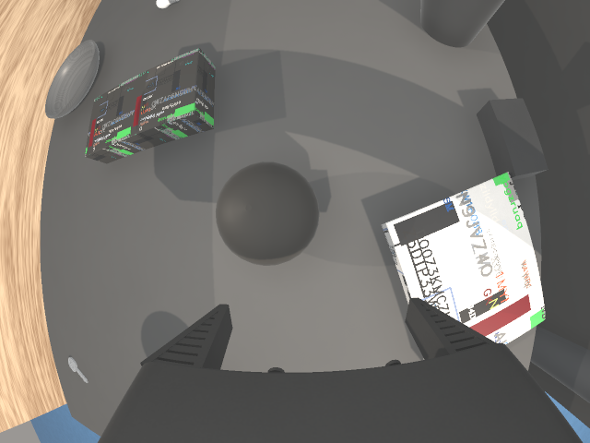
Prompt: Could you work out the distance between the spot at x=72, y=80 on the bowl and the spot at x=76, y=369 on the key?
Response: About 49.5 cm.

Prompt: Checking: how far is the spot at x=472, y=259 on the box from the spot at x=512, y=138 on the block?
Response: About 10.8 cm.

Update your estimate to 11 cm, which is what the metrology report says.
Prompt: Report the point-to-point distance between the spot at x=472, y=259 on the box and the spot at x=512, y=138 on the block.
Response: 11 cm.

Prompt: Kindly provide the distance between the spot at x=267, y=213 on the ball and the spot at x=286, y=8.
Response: About 26.6 cm.

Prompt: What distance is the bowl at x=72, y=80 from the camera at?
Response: About 32.5 cm.

